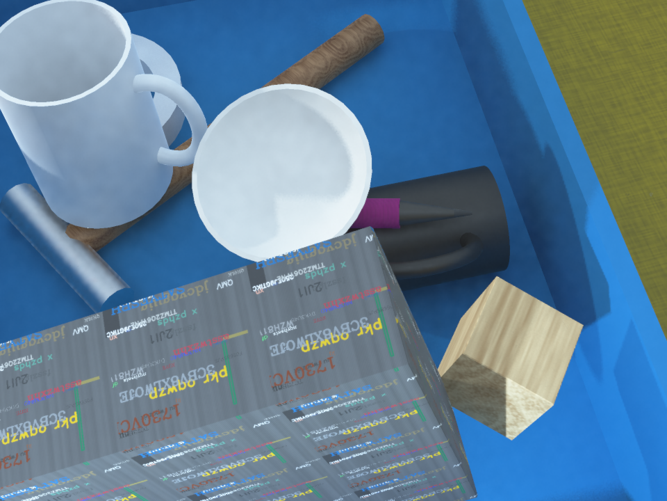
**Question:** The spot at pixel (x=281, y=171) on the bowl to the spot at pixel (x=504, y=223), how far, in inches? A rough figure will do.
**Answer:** 5 in.

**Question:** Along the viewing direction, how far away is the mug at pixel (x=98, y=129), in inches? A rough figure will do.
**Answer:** 25 in.

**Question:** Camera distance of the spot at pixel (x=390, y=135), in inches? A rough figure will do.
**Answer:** 31 in.

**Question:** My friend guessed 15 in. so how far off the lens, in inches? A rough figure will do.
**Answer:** 31 in.

